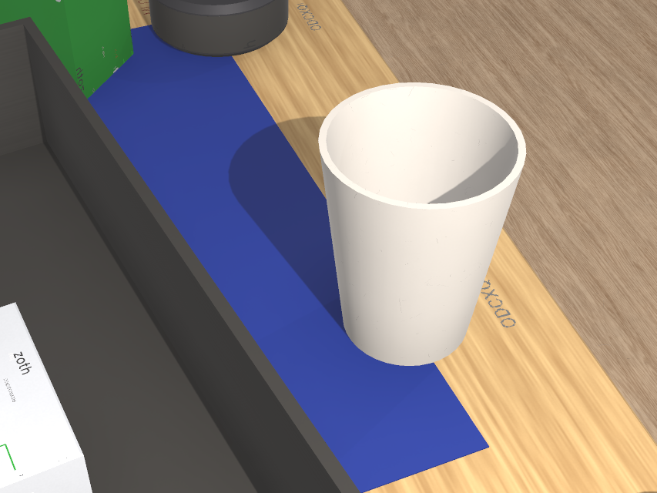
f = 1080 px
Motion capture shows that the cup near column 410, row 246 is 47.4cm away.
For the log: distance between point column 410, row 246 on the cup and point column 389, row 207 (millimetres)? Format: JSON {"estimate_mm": 25}
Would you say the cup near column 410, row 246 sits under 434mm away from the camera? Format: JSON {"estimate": false}
